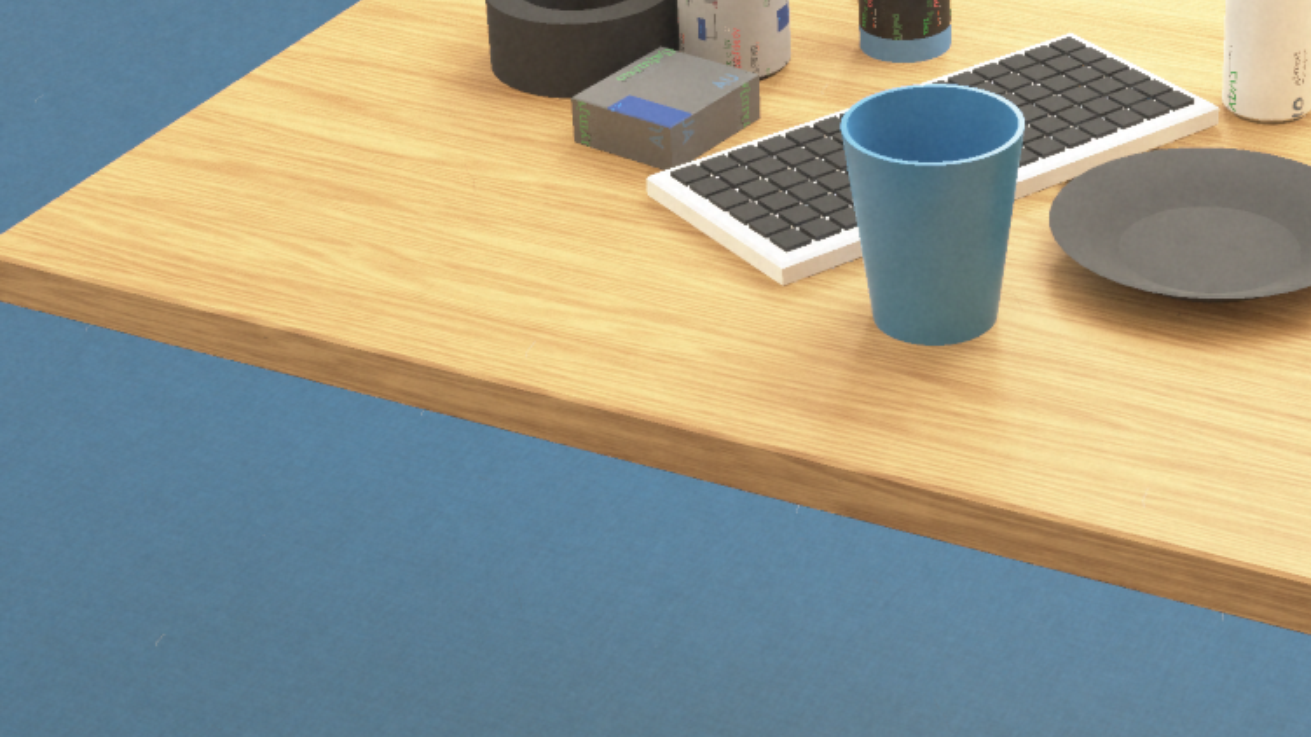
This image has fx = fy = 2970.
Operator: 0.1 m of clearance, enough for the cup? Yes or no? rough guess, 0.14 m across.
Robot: Yes
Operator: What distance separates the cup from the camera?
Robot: Depth: 1.43 m.
